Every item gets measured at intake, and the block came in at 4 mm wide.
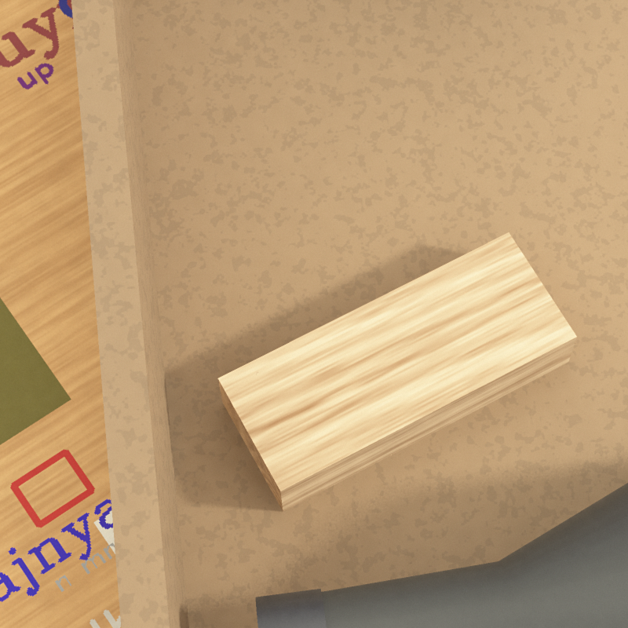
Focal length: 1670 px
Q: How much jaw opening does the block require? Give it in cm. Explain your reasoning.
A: 4 mm can't be right, so I'll go by the picture.
Distance from the camera ≈ 49.1 cm
Edges: (365, 304), (432, 432)
Span in pixels = √((432 − 365)² + (432 − 304)²) = 144 px
Physical span = distance from the camera × span in pixels ÷ focal length = 49.1 × 144 ÷ 1670 = 4.2 cm
